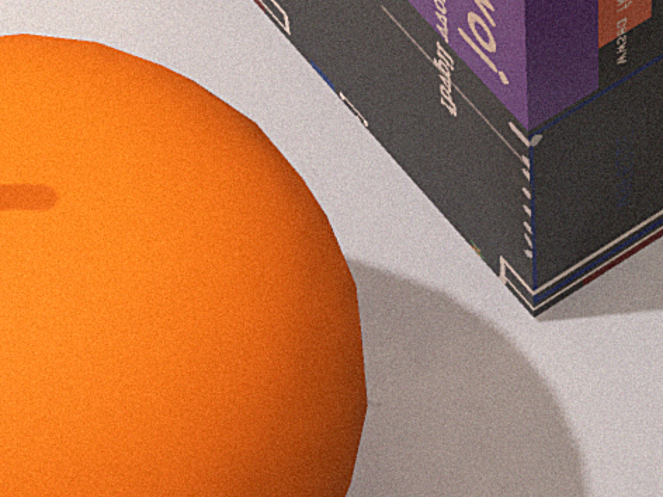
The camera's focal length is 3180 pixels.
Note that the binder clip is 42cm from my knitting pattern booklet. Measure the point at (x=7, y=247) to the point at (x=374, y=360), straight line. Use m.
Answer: 0.065
